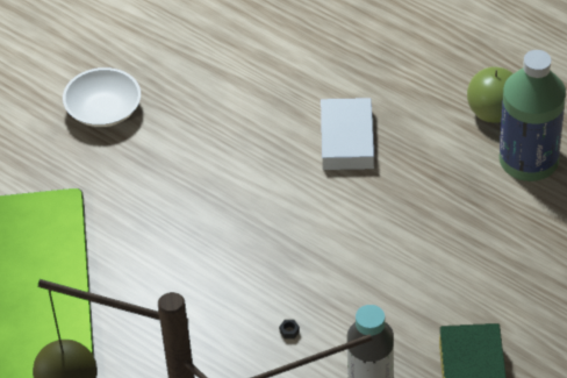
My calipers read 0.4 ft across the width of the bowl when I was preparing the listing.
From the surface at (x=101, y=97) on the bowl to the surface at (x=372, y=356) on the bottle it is 2.5 ft.
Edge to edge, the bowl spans 0.4 ft.
